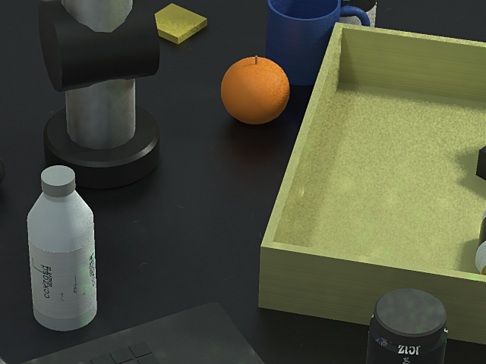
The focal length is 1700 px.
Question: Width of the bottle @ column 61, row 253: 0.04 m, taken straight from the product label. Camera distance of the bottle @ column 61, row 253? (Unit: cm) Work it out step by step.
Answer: True size ≈ 4.0 cm (as stated)
Edge pixels: (29, 249), (94, 246)
Size in pixels = sqrt((94 - 29)^2 + (249 - 246)^2) = 65 px
Distance from the camera = focal length * true size / size in pixels = 1700 * 4.0 / 65 = 104.6 cm
